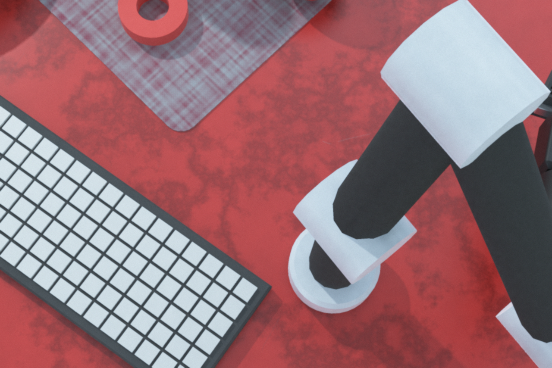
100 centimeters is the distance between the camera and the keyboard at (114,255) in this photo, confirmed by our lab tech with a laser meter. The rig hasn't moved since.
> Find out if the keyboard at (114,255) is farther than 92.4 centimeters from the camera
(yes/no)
yes
